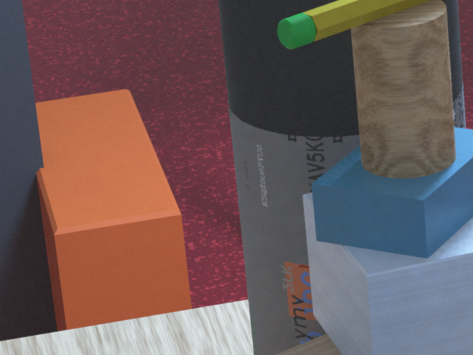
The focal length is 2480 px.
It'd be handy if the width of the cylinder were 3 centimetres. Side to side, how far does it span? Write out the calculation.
Distance ~ 82.2 cm
Edge pixels: (356, 93), (451, 85)
Size in pixels = sqrt((451 - 356)**2 + (93 - 85)**2) = 95 px
Real size = distance * size in pixels / focal length = 82.2 * 95 / 2480 = 3.1 cm
